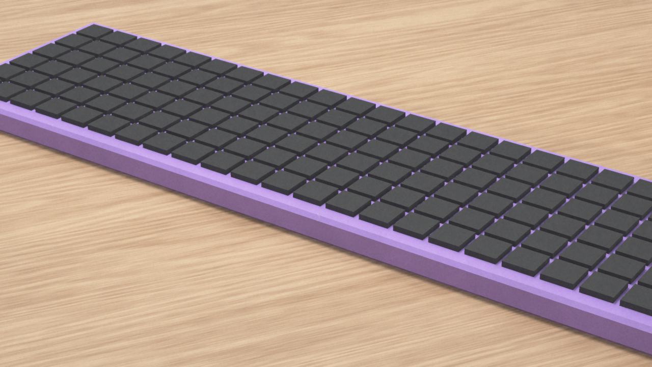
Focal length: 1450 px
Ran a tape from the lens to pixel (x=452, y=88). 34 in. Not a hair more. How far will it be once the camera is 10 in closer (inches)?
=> 24 in
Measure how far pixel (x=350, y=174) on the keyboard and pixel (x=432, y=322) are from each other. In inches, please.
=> About 4.5 in
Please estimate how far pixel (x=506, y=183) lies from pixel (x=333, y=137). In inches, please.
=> About 3.9 in
